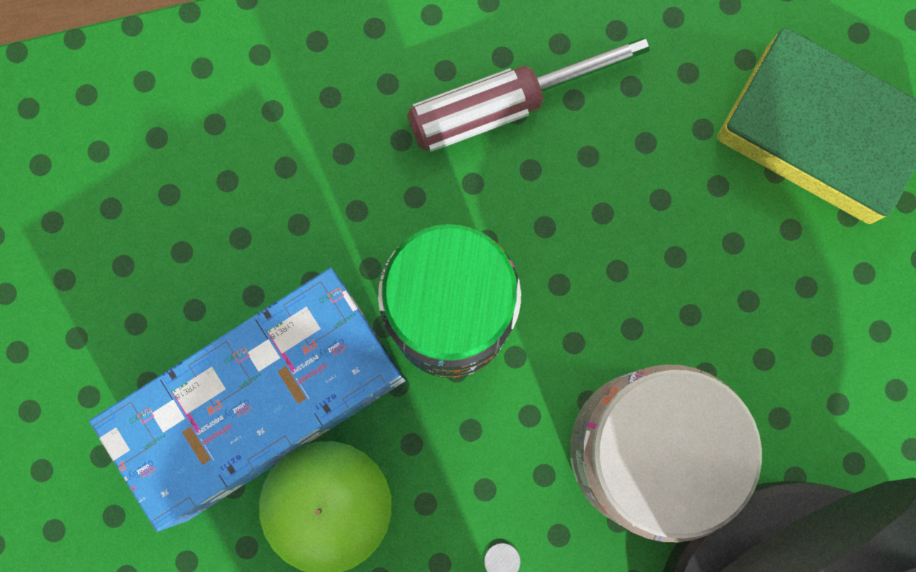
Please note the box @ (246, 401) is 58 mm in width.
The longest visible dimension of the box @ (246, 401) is 124 mm.
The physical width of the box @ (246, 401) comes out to 58 mm.
